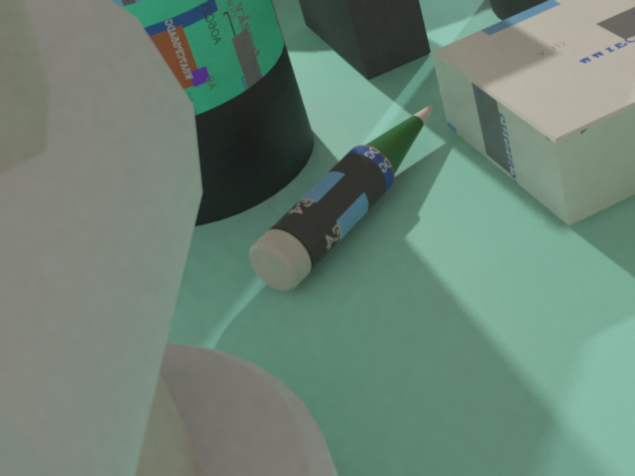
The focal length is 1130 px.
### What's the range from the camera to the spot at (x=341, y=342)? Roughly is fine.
about 0.31 m

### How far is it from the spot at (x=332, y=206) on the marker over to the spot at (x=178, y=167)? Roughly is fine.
about 0.13 m

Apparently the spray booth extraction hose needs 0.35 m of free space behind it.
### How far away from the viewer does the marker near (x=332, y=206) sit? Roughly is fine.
about 0.34 m

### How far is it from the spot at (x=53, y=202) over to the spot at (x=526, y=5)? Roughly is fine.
about 0.29 m

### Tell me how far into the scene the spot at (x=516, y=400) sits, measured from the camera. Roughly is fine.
about 0.28 m

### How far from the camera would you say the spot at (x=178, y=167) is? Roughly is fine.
about 0.22 m

